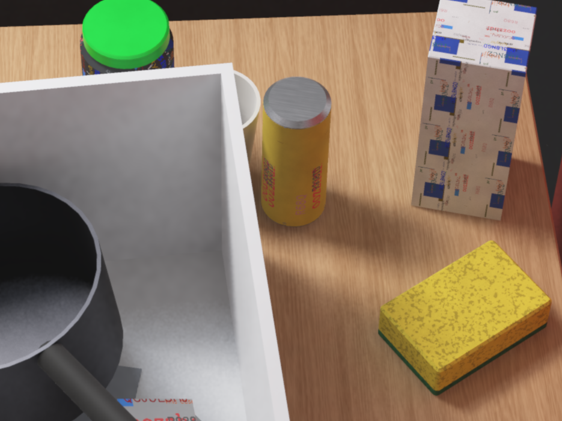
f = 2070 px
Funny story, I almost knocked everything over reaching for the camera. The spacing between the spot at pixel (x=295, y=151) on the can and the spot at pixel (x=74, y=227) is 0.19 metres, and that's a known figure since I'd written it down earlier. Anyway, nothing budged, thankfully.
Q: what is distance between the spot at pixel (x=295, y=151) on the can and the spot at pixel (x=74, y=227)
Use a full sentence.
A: The segment joining the spot at pixel (x=295, y=151) on the can and the spot at pixel (x=74, y=227) has a length of 0.19 metres.
